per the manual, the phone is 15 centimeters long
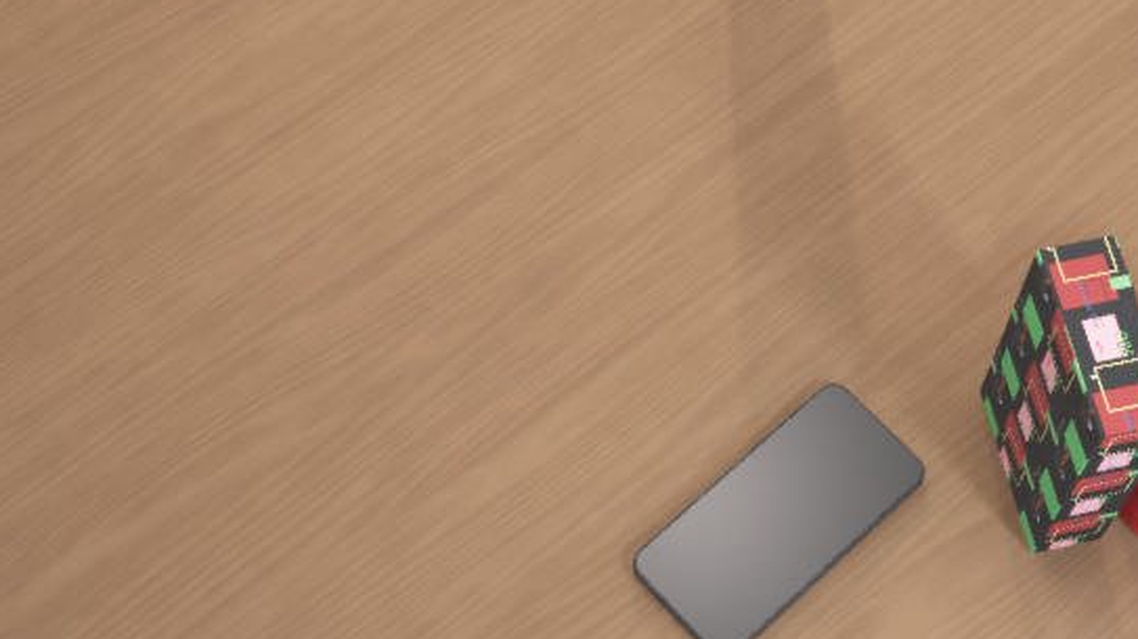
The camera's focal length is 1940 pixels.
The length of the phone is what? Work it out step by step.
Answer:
True span = 15.0 cm (given)
No estimate is needed, so the answer is 15.0 cm.
